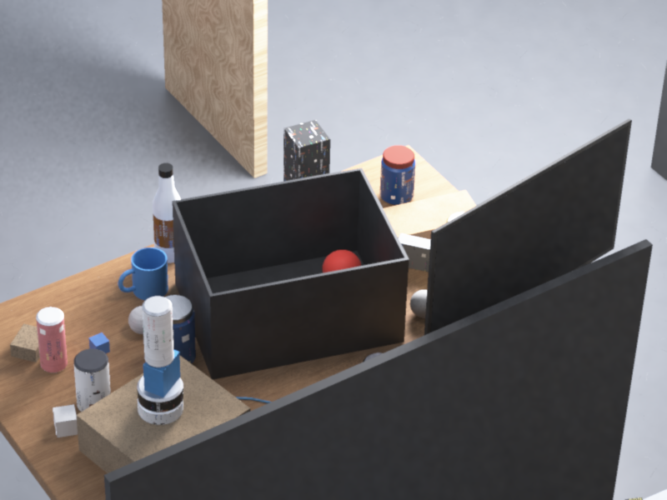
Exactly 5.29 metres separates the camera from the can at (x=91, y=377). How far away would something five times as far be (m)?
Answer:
26.45 metres.
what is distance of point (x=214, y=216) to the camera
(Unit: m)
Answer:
5.65 metres.
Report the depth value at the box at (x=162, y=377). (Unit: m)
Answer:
5.08 metres.
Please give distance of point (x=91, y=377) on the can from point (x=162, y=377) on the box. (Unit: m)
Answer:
0.28 metres.
